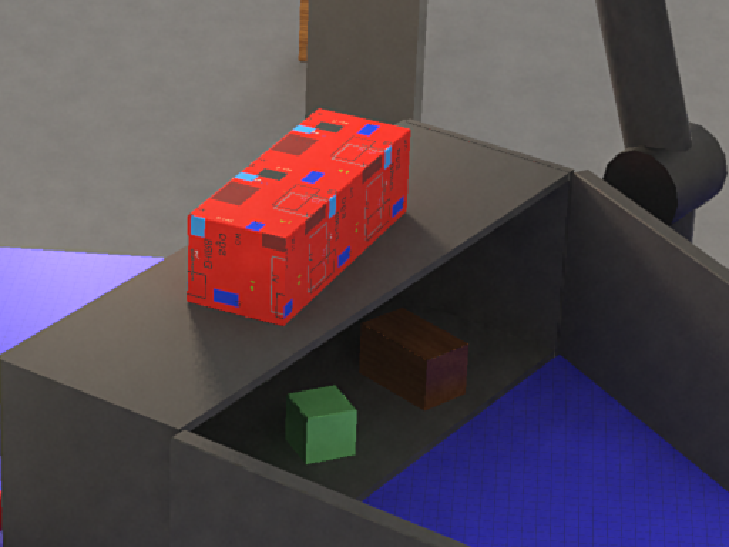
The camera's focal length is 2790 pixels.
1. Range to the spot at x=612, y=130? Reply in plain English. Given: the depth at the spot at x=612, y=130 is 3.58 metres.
The distance between the lens and the spot at x=612, y=130 is 3.58 metres.
